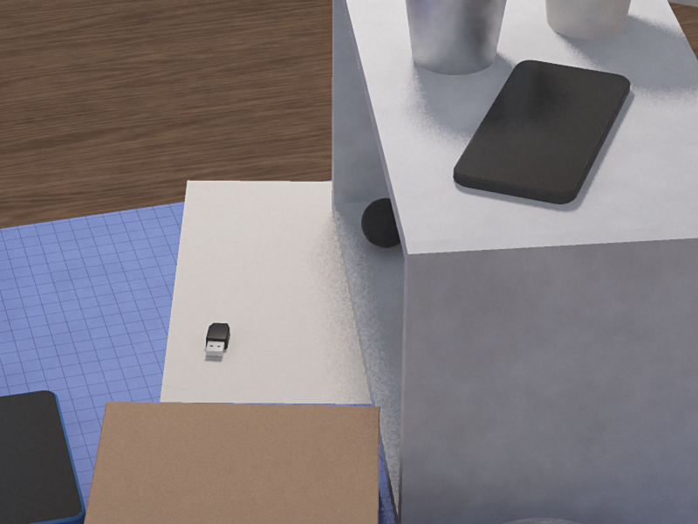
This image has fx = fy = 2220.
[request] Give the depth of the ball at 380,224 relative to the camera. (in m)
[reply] Roughly 1.65 meters from the viewpoint.
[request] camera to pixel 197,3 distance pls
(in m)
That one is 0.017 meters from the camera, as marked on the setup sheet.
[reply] It looks closer to 3.93 meters, so I'd double-check that 0.017 meters.
